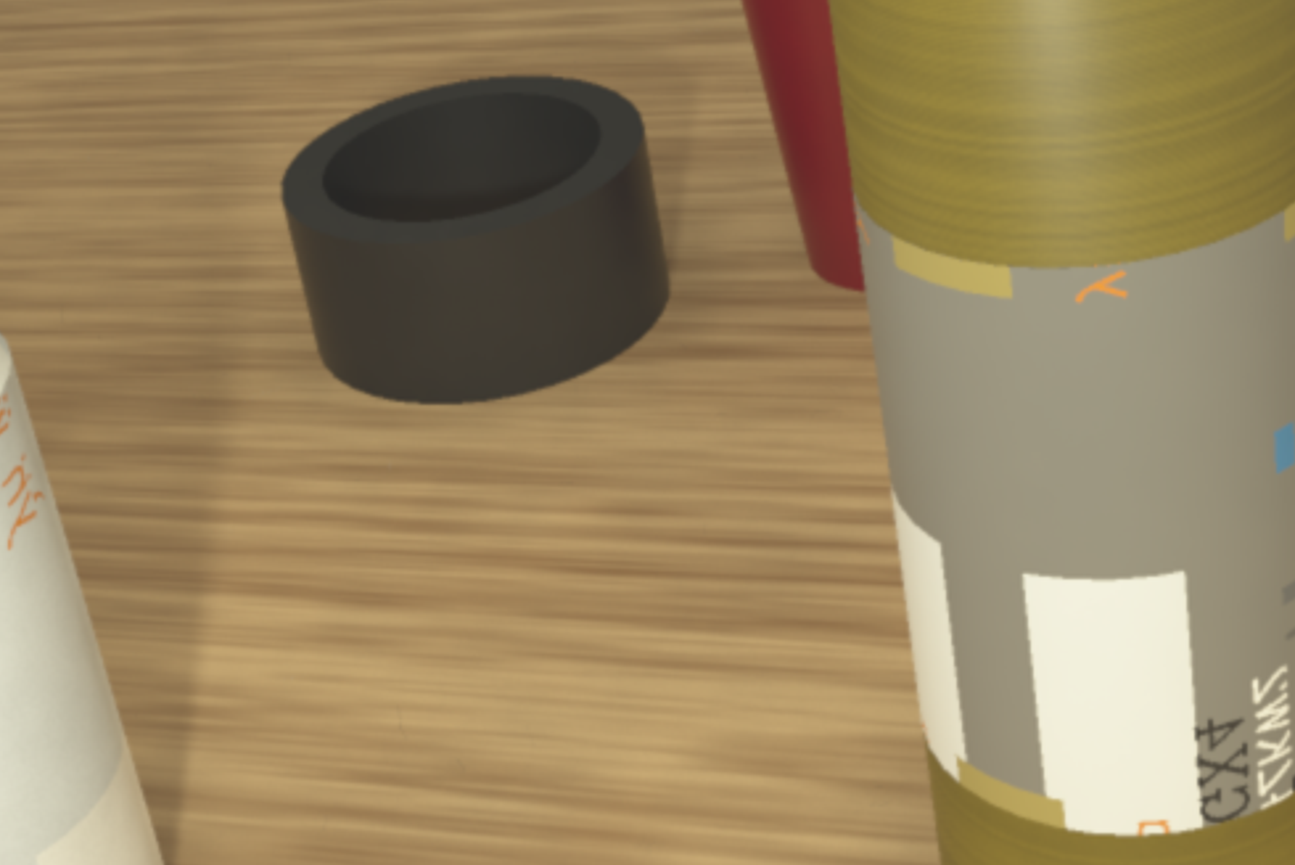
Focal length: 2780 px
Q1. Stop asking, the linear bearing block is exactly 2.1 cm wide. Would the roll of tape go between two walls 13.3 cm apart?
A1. yep

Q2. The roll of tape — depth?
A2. 70.5 cm

